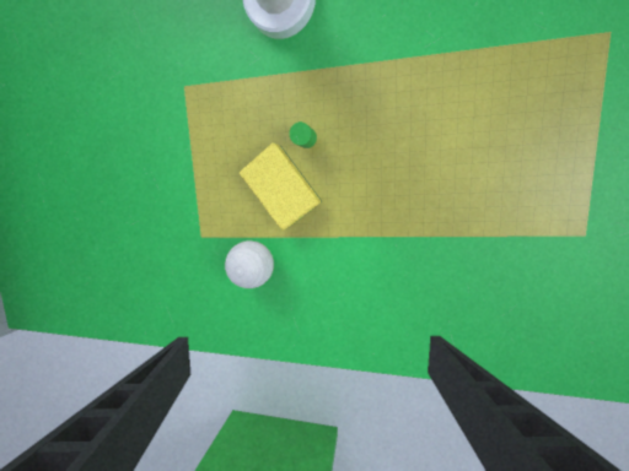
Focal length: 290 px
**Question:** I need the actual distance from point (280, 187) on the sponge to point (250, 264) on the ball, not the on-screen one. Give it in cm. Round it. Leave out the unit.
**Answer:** 11

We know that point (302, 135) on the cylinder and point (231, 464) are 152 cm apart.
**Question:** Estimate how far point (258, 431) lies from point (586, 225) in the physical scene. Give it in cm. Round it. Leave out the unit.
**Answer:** 162

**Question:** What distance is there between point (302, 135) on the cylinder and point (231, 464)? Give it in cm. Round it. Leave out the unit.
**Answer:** 152

